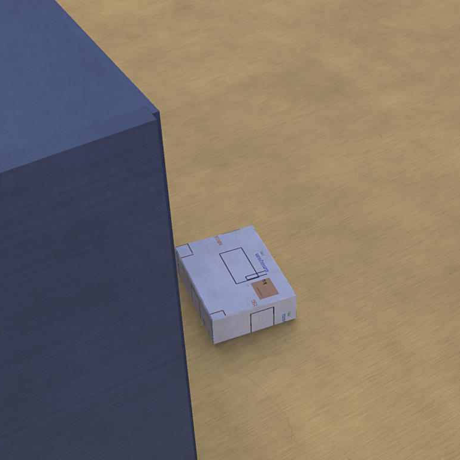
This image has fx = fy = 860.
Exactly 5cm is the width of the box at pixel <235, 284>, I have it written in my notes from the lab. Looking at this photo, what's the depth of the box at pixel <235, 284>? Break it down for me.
Physical size = 5.0 cm, as given
Edge pixels: (189, 297), (279, 268)
Apparent size = sqrt((279 - 189)^2 + (297 - 268)^2) = 95 px
Depth = focal length * physical size / apparent size = 860 * 5.0 / 95 = 45.3 cm
